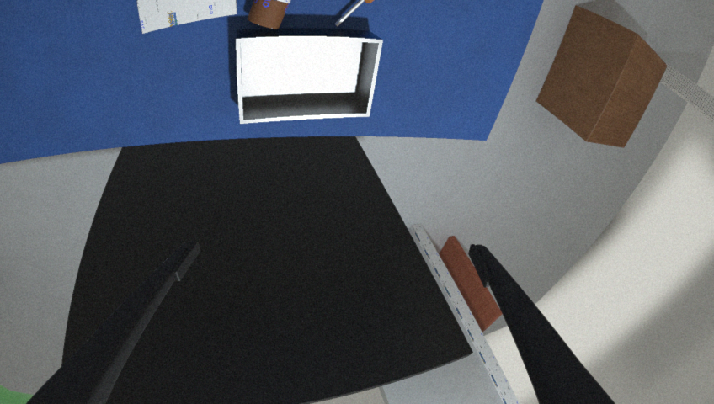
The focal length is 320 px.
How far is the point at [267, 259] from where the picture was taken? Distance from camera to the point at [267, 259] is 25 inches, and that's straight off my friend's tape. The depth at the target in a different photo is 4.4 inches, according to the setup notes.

25 inches

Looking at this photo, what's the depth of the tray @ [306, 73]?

12.8 inches

